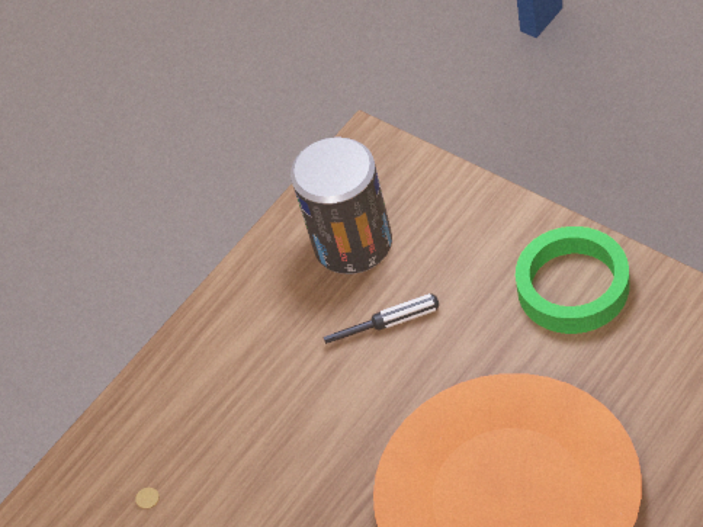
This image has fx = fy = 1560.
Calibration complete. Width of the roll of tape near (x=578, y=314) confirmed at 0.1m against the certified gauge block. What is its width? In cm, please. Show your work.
Actual size = 10.0 cm (from the question)
So the width is 10.0 cm.
